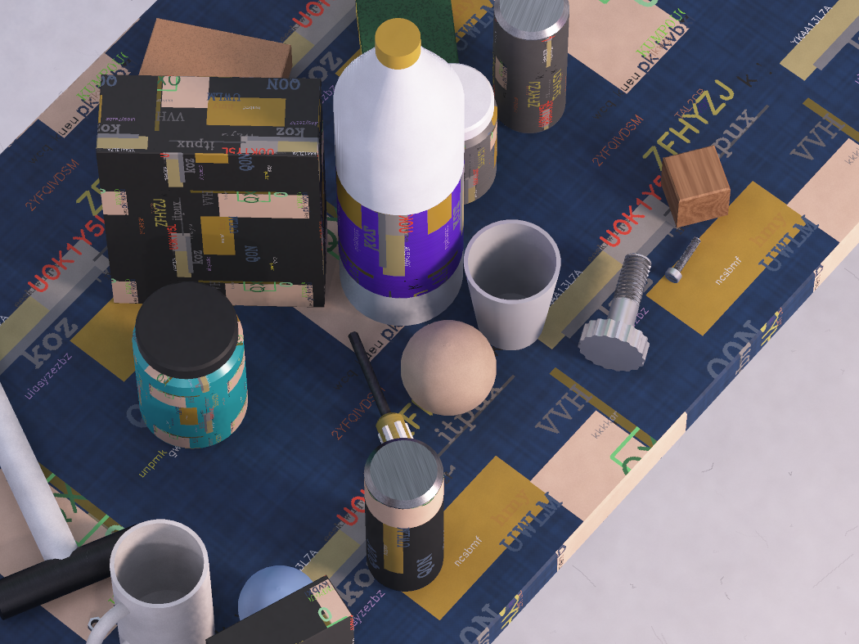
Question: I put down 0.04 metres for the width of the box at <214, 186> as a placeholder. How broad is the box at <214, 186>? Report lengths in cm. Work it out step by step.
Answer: Distance ≈ 332.1 cm
Edges: (101, 188), (325, 193)
Apparent span = √((325 - 101)² + (193 - 188)²) = 224 px
Focal length ≈ 4880 px
Physical span = distance · apparent span / focal length = 332.1 · 224 / 4880 = 15.2 cm
